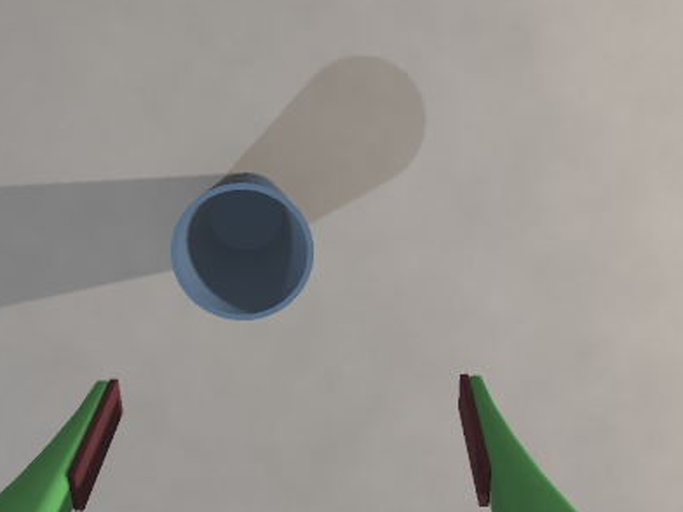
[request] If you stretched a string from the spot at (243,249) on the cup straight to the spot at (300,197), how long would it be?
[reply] roughly 4.4 centimeters
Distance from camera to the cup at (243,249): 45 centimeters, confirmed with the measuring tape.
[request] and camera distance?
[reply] 45 centimeters
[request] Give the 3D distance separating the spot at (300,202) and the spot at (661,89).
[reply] roughly 20.1 centimeters
